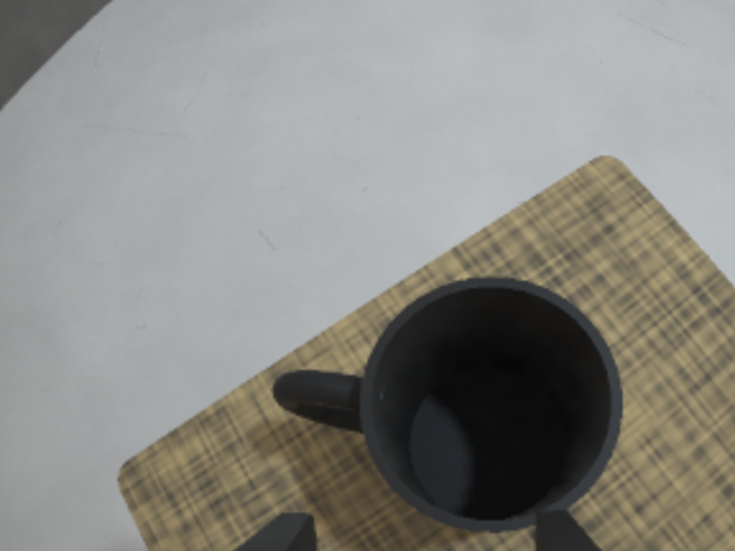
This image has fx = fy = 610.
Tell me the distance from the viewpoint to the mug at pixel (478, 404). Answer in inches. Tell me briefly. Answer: Approximately 9.1 inches.
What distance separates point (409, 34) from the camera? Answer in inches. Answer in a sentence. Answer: It's about 12.7 inches away.
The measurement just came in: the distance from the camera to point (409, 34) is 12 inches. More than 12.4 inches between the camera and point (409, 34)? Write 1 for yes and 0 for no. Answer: 0
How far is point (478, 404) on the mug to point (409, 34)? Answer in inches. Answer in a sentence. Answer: I get 7.8 inches.
